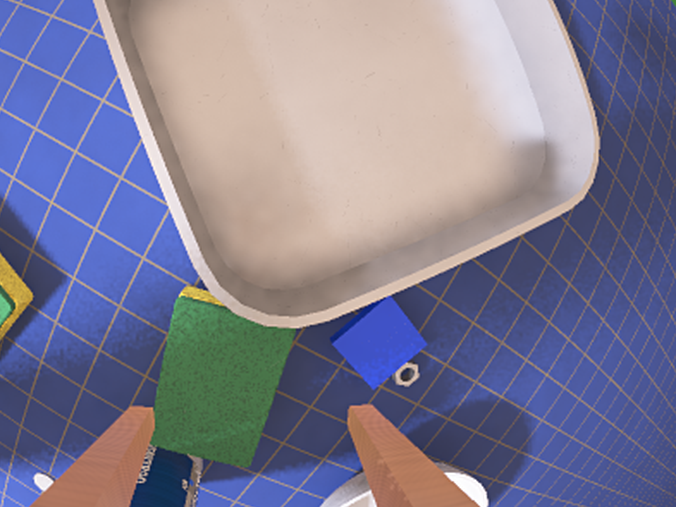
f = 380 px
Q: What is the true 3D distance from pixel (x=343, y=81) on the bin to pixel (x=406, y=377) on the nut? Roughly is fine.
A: about 19 cm
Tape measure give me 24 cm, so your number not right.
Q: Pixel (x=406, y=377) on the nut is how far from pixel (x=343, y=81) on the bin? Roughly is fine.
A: 24 cm
